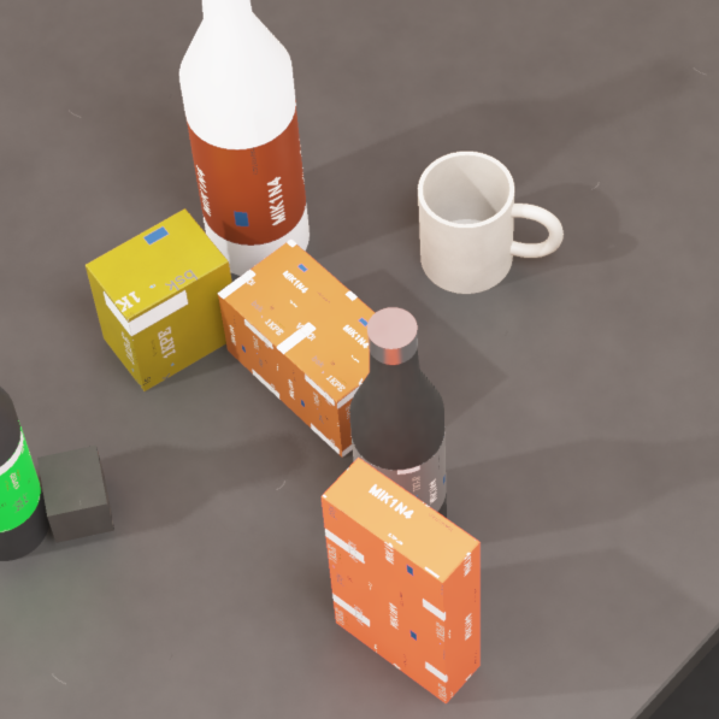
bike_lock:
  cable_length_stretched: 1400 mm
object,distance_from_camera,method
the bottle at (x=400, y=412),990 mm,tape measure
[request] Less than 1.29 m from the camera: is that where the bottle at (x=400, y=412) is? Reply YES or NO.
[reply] YES
